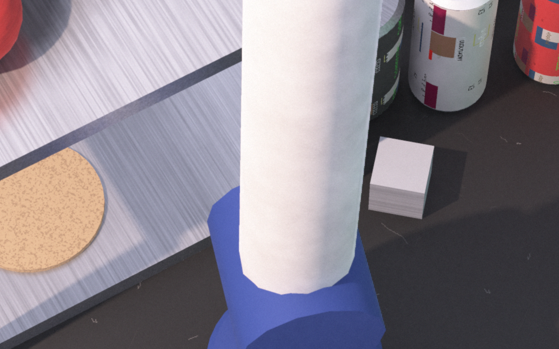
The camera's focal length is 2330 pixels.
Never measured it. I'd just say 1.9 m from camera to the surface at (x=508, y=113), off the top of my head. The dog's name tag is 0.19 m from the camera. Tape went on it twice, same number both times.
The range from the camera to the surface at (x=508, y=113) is 1.57 m.
